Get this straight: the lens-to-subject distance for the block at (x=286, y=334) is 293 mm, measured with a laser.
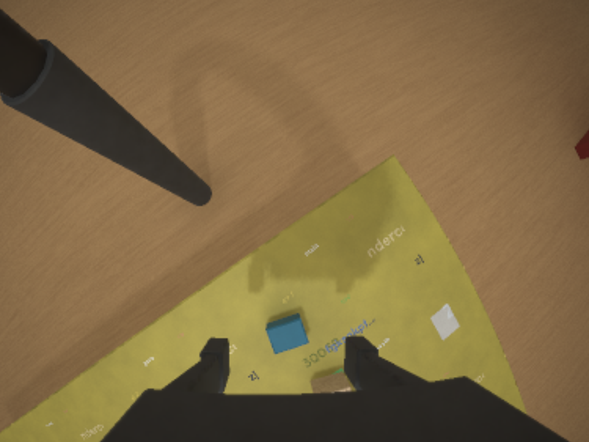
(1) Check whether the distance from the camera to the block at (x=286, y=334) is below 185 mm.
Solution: No.
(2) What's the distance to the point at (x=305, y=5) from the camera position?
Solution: About 1565 mm.
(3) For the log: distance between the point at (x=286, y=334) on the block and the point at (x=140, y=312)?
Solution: About 1342 mm.
